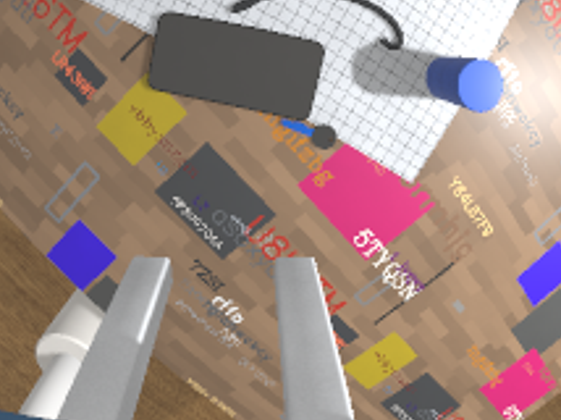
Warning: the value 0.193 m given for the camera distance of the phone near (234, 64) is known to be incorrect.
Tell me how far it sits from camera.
~0.354 m
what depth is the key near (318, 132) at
~0.381 m
